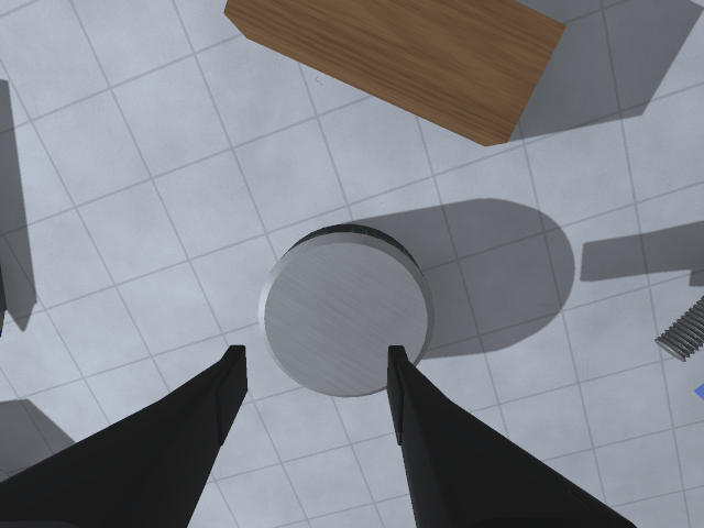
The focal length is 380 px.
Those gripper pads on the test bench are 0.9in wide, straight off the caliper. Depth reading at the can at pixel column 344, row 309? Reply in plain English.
I'd estimate 7in.
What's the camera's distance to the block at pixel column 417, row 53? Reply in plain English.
About 6in.
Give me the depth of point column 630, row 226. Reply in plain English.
It's about 7.8in away.
